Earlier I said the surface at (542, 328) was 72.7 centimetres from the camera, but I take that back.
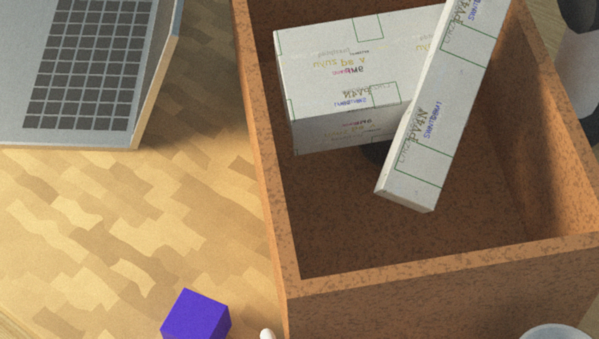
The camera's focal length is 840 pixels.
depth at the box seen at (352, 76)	71.3 centimetres
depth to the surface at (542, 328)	65.8 centimetres
